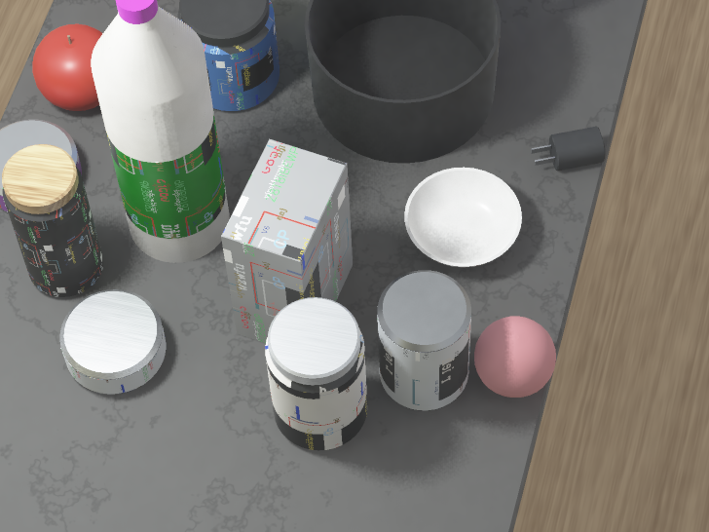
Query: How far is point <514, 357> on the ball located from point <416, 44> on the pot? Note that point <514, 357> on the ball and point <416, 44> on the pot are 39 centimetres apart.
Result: 39 centimetres
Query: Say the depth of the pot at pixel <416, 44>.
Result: 192 centimetres
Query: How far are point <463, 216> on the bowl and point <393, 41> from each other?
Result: 21 centimetres
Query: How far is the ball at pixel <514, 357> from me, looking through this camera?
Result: 167 centimetres
